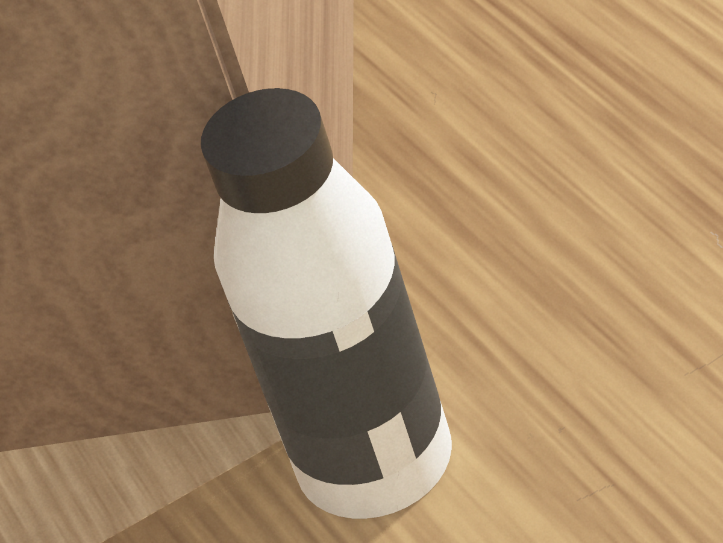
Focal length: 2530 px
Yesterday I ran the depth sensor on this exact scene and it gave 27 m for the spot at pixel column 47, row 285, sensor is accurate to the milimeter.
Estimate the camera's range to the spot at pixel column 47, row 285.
27 m can't be right. It looks like about 26.8 inches.

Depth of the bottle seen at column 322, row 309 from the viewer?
Its depth is about 24.6 inches.

